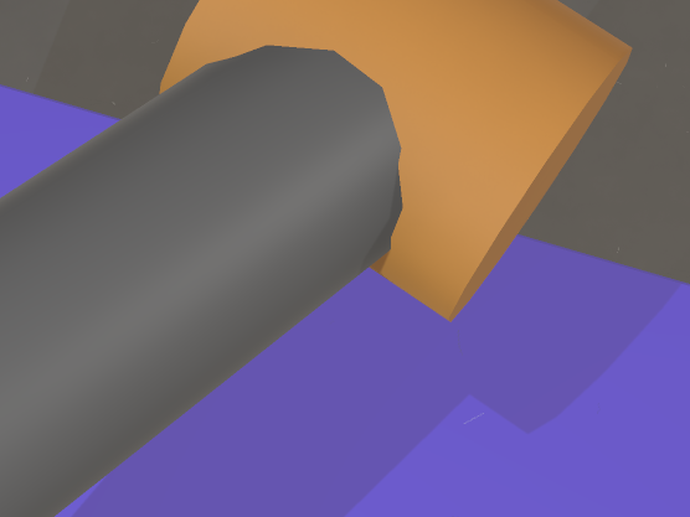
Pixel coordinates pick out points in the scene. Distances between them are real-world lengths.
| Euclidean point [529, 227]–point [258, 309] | 48.2 inches |
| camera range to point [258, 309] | 18.5 inches |
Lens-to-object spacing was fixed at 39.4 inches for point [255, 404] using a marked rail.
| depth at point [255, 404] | 39.4 inches |
